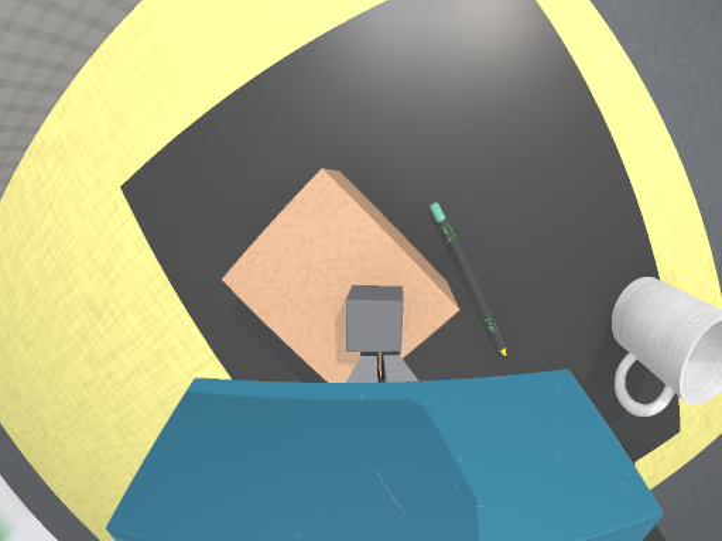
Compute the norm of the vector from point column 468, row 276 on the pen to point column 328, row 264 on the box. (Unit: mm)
approximately 115mm
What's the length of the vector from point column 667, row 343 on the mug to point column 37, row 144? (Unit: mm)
approximately 622mm
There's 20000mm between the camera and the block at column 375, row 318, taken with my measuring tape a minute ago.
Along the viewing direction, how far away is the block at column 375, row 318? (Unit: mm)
Roughly 195mm. The 20000mm figure must have the wrong number or unit.
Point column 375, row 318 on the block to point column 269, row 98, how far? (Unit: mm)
approximately 193mm
